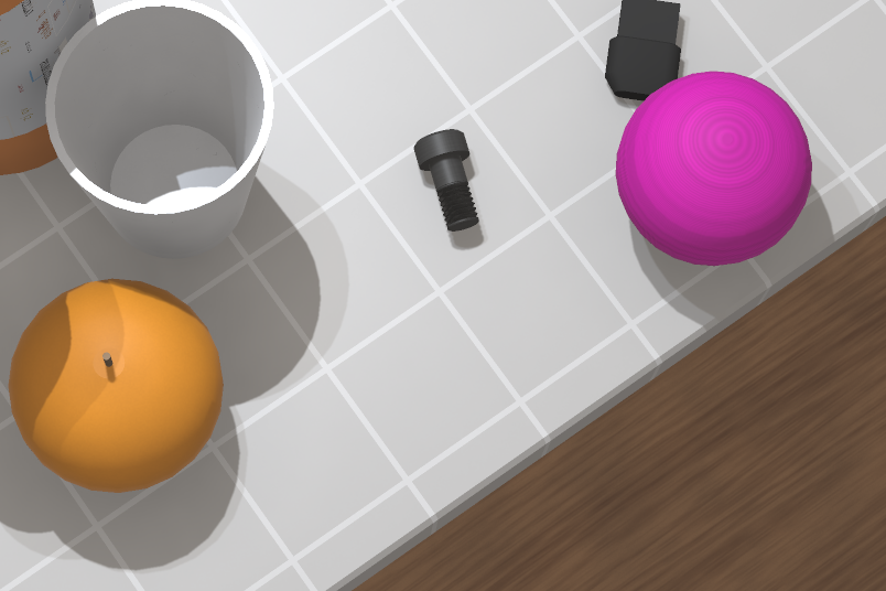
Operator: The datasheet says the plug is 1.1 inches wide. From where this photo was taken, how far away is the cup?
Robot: About 42.3 inches
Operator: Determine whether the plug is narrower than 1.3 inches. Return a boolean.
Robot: True
